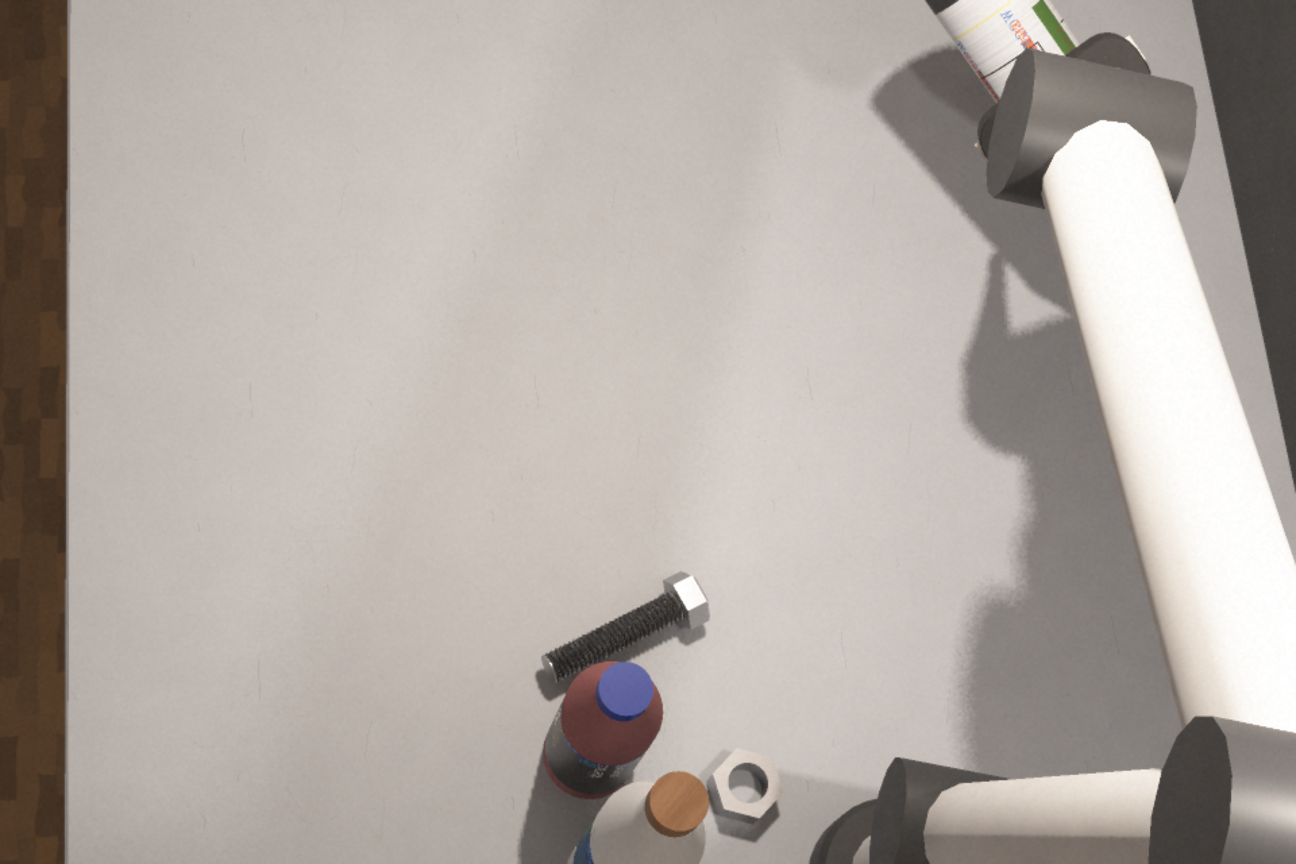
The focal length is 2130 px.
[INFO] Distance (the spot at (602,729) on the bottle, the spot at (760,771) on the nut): 161 millimetres
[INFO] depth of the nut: 1294 millimetres
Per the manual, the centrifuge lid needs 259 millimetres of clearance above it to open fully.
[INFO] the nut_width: 47 millimetres
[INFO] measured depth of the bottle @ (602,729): 1170 millimetres
